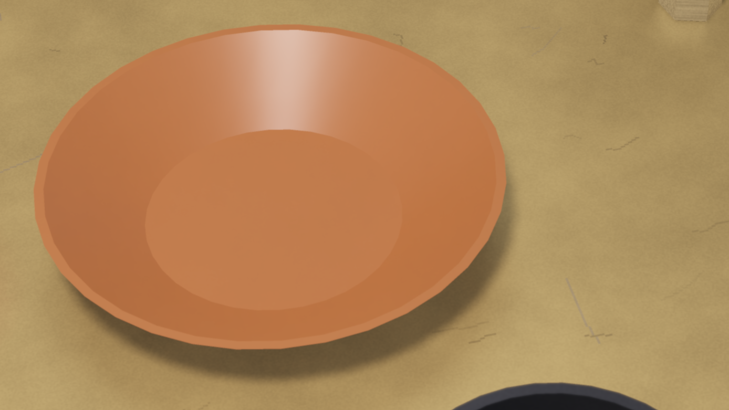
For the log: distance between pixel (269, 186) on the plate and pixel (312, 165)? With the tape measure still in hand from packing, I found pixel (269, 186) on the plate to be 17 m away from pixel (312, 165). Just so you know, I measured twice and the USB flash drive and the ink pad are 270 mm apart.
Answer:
It looks closer to 17 mm, so I'd double-check that 17 m.
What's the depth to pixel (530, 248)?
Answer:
578 mm
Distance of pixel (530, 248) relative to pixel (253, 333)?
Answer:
98 mm
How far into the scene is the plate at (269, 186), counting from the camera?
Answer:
595 mm
